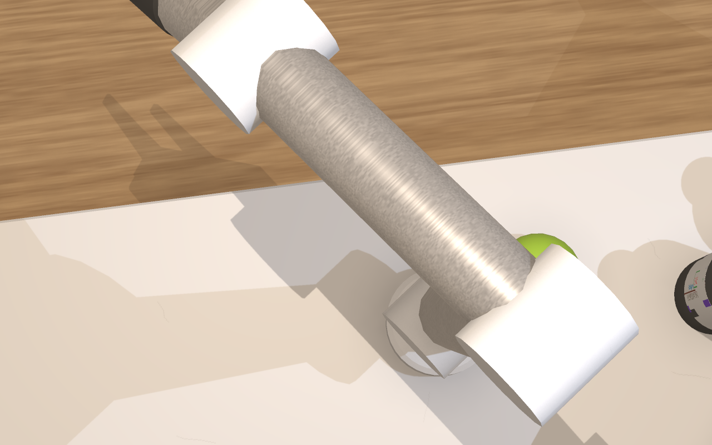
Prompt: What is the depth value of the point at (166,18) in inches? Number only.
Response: 37.6

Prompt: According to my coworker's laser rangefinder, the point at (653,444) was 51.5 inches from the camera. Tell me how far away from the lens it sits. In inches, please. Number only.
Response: 51.5

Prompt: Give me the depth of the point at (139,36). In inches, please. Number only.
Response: 83.2

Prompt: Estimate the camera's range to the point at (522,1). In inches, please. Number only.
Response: 83.4

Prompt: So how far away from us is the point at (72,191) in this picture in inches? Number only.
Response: 82.3

